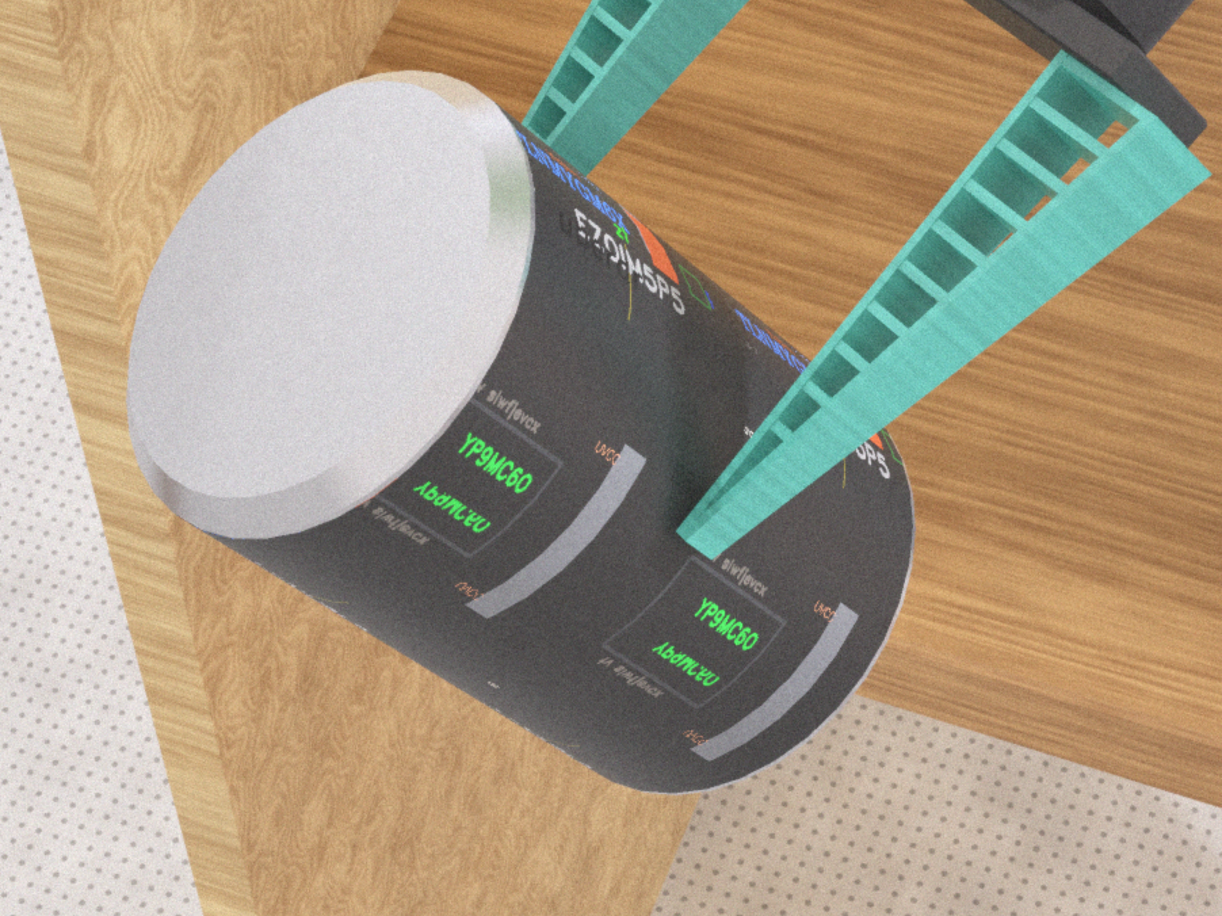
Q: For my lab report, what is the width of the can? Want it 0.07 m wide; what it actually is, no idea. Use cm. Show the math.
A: Distance ≈ 49.6 cm
Opposite edges: (398, 651), (654, 233)
Size in pixels = √((654 - 398)² + (651 - 233)²) = 490 px
Focal length ≈ 3380 px
Real size = distance · size in pixels / focal length = 49.6 · 490 / 3380 = 7.2 cm
